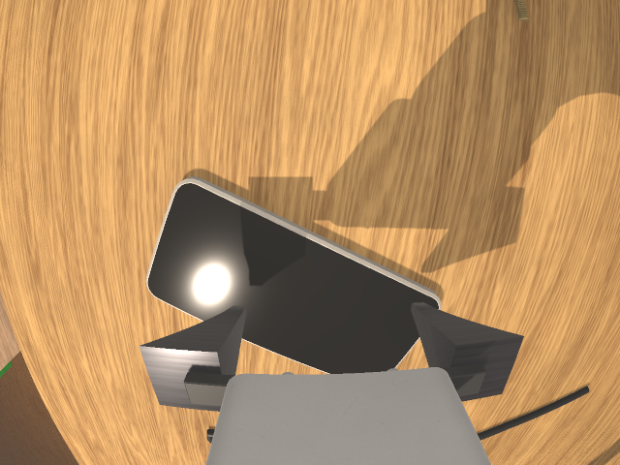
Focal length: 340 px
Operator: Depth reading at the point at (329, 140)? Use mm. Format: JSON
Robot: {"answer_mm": 154}
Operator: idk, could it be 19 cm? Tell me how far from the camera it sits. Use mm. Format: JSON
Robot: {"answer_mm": 154}
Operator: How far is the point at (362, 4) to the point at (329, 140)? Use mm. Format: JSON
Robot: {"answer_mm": 69}
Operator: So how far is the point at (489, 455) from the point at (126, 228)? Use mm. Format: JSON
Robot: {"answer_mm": 355}
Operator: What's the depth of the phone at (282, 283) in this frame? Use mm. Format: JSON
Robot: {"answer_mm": 171}
